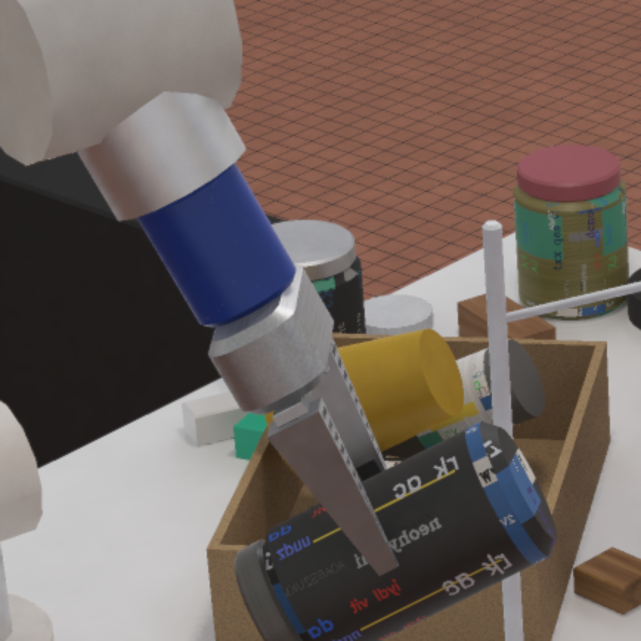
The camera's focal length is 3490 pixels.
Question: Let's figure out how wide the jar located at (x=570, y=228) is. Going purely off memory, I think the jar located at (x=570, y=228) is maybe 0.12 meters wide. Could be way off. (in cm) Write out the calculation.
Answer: Depth ≈ 250.9 cm
Edge pixels: (516, 227), (627, 221)
Size in the image = √((627 − 516)² + (227 − 221)²) = 111 px
Real size = depth × size in the image / focal length = 250.9 × 111 / 3490 = 8.0 cm
